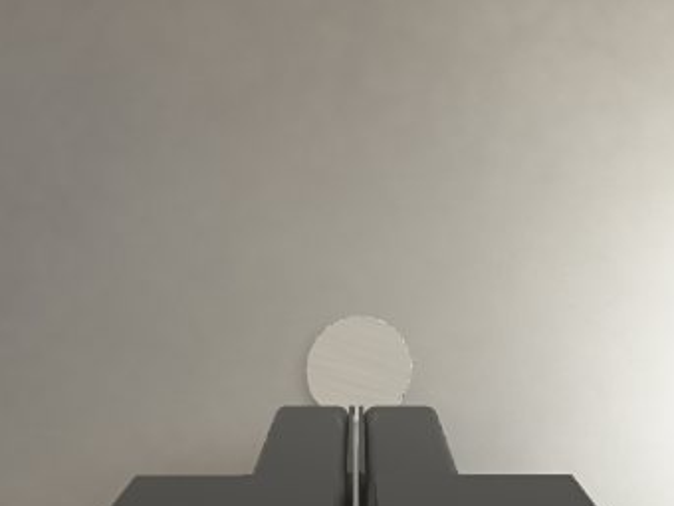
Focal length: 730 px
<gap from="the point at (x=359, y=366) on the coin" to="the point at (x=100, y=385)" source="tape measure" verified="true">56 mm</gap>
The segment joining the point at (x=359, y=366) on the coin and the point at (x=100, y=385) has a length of 56 mm.
